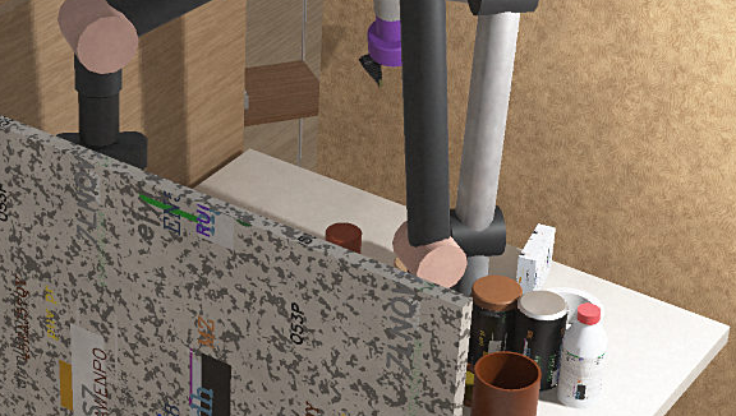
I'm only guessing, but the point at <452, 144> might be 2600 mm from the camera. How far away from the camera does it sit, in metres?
3.22

